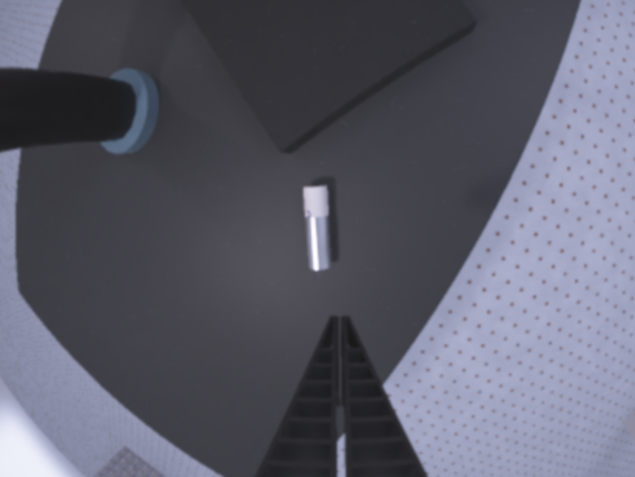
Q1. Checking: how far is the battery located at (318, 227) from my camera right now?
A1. 24.8 cm

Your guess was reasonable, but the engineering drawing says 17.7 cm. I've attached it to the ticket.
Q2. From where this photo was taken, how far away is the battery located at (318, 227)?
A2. 17.7 cm

